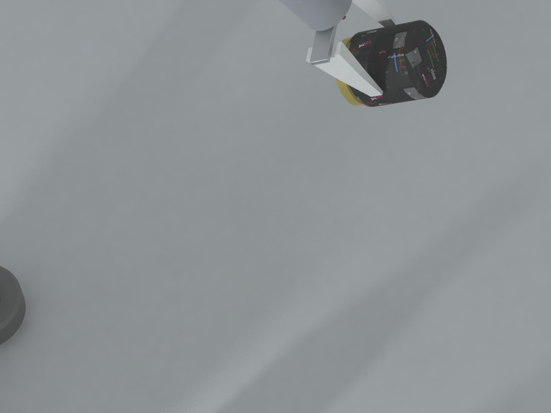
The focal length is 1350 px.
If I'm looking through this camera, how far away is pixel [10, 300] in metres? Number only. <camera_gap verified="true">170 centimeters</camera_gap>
1.7

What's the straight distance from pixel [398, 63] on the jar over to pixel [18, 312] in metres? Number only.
0.58

